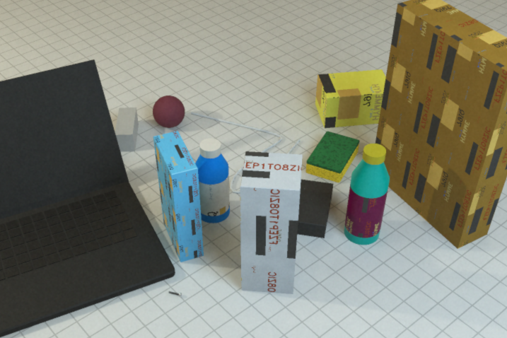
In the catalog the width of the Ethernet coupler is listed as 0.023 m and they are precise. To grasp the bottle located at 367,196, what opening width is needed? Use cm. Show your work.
Distance ~ 92.9 cm
Edge pixels: (349, 191), (386, 197)
Apparent size = sqrt((386 - 349)**2 + (197 - 191)**2) = 37 px
Focal length ~ 670 px
Real size = distance * apparent size / focal length = 92.9 * 37 / 670 = 5.1 cm
